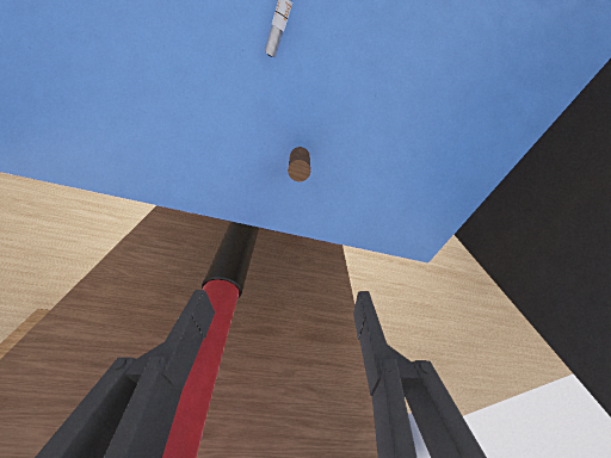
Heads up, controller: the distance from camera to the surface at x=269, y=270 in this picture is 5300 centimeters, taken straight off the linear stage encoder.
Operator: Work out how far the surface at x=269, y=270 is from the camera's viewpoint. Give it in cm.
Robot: I think there's been a mix-up: it looks like 80.6 centimeters, not 5300 centimeters.
